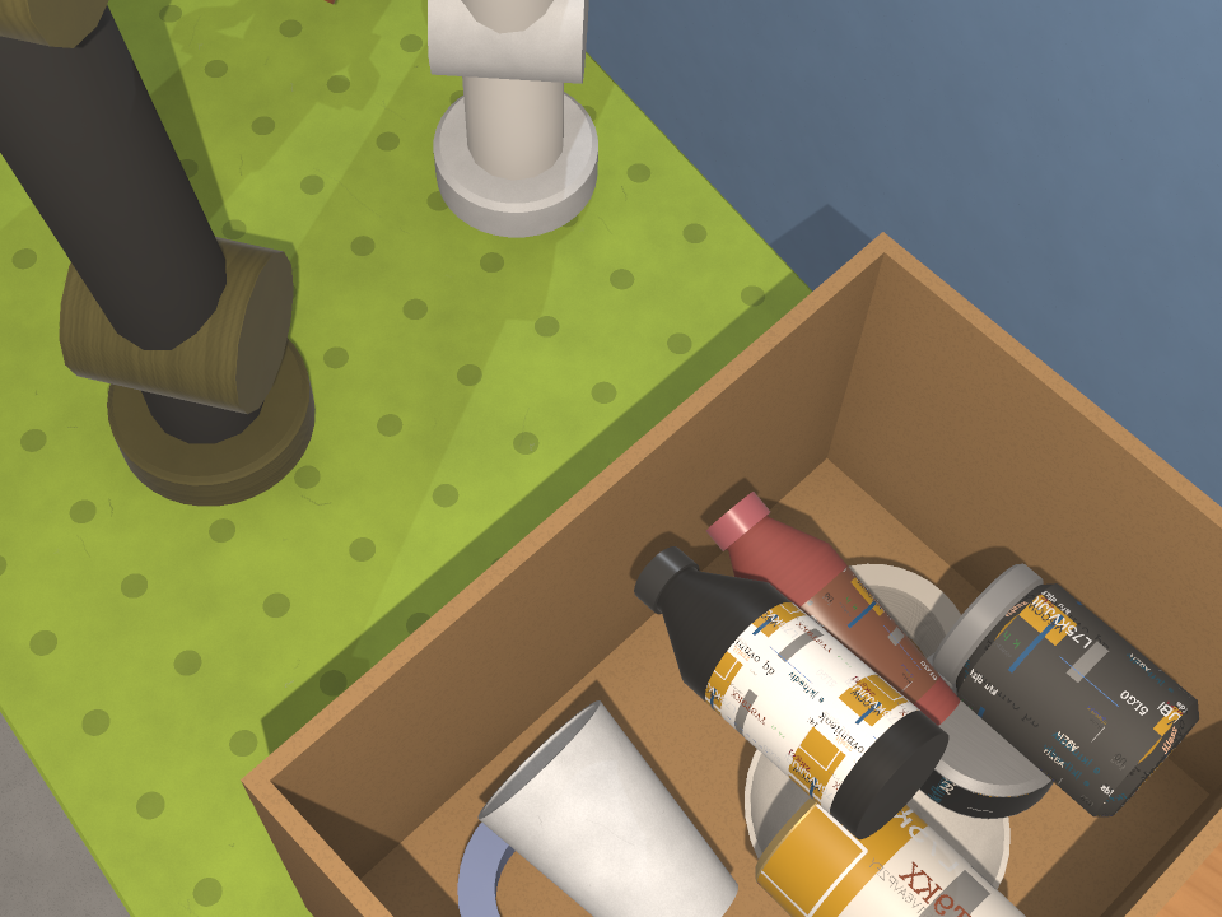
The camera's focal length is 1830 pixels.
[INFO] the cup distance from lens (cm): 86.3
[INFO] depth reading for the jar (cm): 83.4
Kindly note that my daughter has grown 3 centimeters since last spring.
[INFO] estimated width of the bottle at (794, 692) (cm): 5.8
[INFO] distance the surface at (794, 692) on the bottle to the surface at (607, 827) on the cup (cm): 13.3
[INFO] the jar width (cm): 7.1
